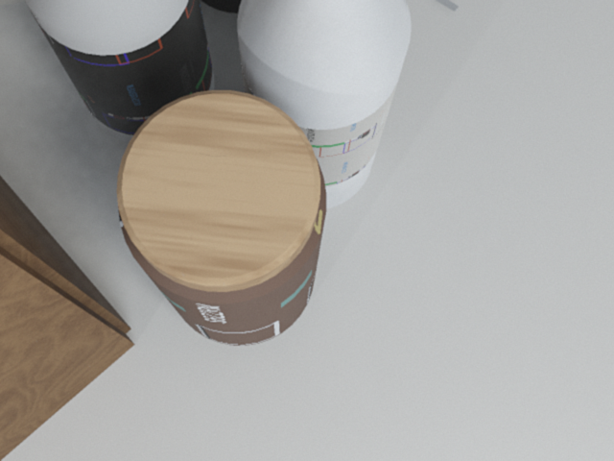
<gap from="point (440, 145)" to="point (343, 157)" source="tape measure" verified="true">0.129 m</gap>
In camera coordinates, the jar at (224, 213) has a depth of 0.362 m.
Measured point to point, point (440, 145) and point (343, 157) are 0.129 m apart.
